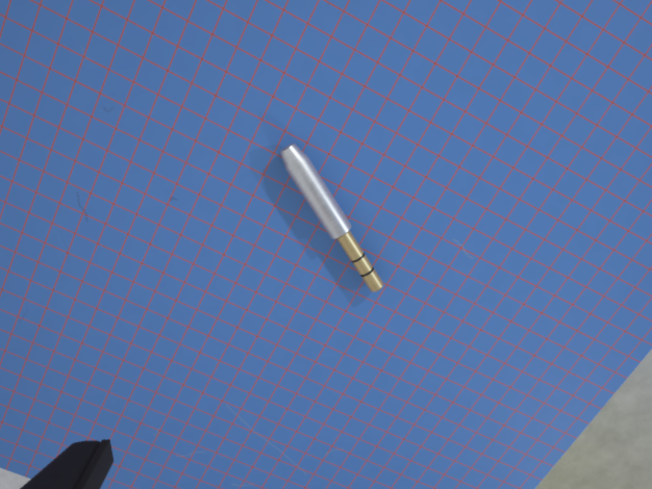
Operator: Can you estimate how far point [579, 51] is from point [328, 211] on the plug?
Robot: around 11.1cm
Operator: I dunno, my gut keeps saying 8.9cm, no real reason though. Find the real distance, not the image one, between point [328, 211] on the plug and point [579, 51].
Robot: around 11.1cm
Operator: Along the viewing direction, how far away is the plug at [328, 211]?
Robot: around 21.9cm
